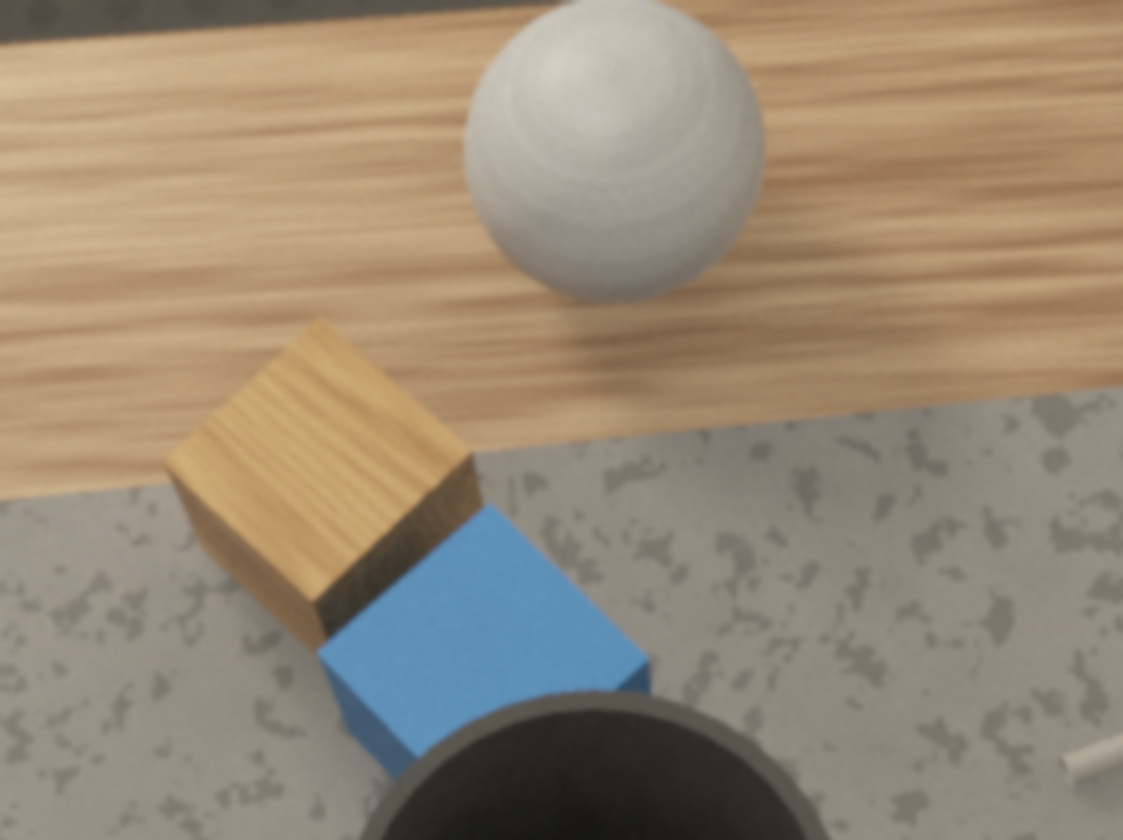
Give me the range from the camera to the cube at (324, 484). 499 mm
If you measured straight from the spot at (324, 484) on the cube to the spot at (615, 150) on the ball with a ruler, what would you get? 79 mm
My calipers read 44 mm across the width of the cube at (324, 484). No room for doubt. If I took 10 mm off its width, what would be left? 34 mm
